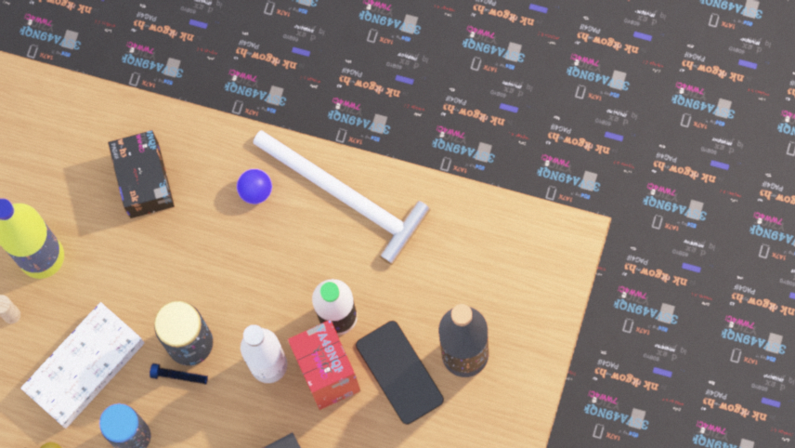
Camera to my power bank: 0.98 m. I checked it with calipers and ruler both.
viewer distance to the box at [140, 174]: 3.8 m
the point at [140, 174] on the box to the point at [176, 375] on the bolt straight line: 0.3 m
